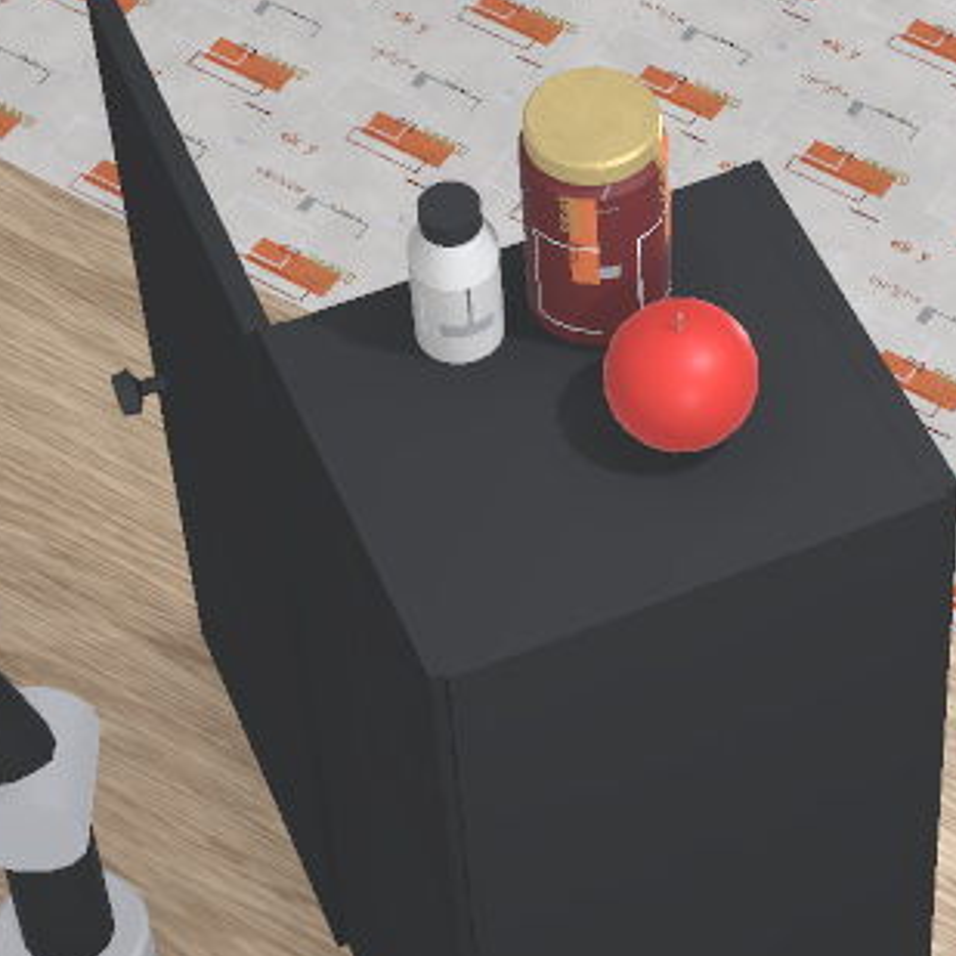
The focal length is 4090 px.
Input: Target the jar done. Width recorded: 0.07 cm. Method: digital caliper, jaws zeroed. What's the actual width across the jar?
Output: 0.07 cm can't be right. It looks like about 0.07 m.
